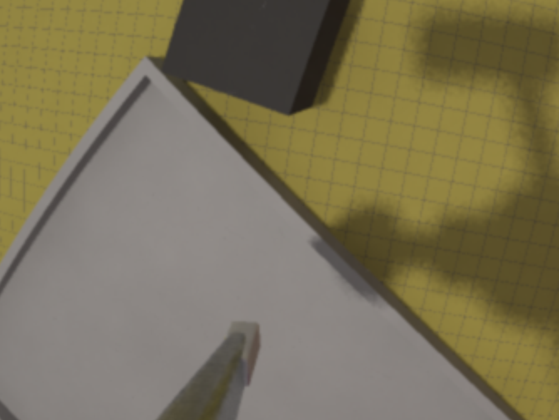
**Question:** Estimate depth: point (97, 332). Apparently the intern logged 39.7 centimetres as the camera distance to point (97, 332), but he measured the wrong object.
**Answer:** 29 centimetres

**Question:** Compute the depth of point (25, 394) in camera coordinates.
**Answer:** 32.3 centimetres

